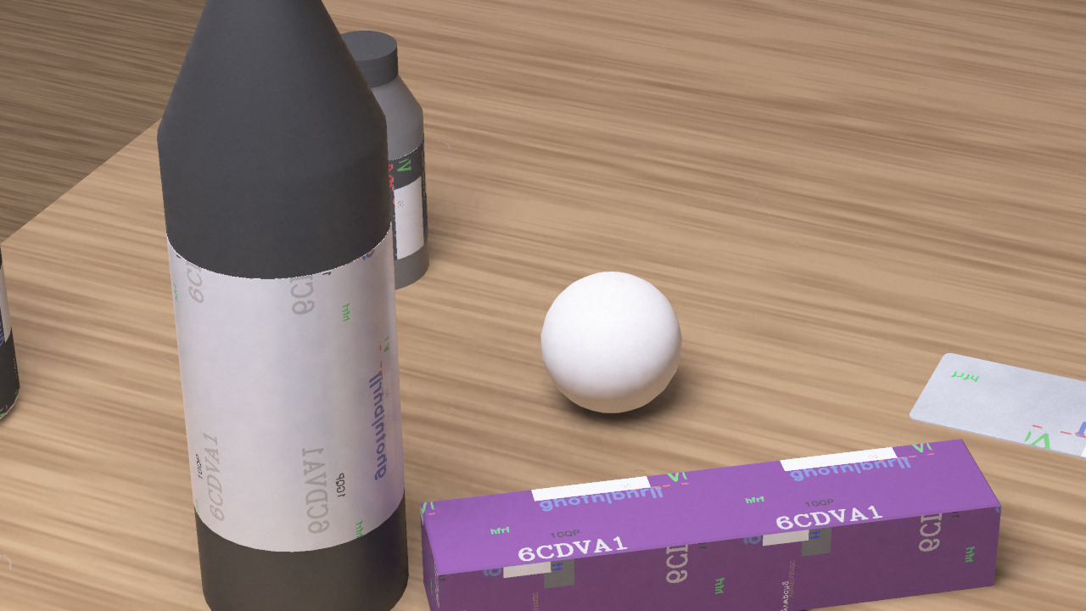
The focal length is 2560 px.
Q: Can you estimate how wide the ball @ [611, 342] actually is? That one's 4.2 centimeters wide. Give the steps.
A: True size ≈ 4.2 cm (your figure)
No estimate is needed, so the answer is 4.2 cm.
